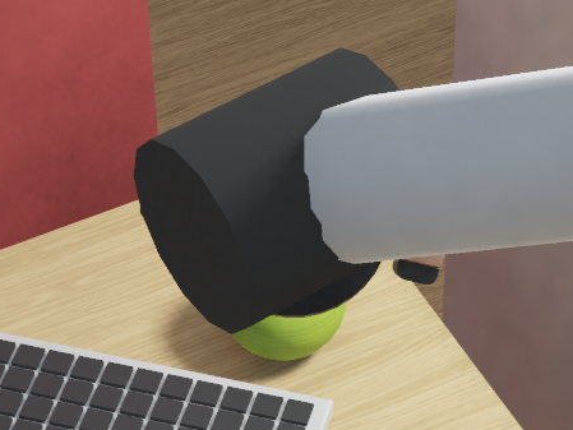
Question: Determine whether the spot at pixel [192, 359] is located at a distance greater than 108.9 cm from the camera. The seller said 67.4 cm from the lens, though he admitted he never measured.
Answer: Yep

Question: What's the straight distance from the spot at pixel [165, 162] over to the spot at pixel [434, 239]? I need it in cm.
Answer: 8.9 cm

